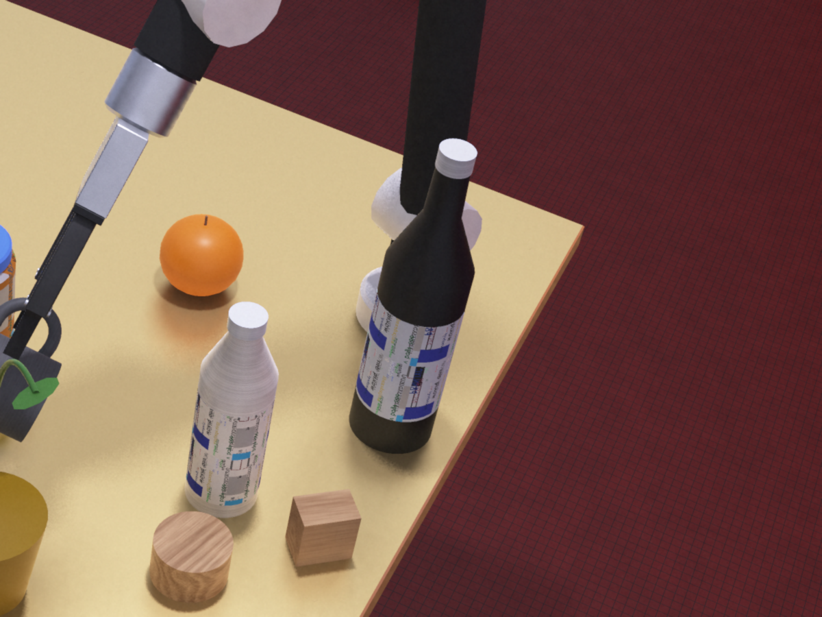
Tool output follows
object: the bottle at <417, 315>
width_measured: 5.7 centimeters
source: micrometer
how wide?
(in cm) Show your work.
True span ~ 5.7 cm (from the question)
There's nothing to calculate: the width is 5.7 cm.
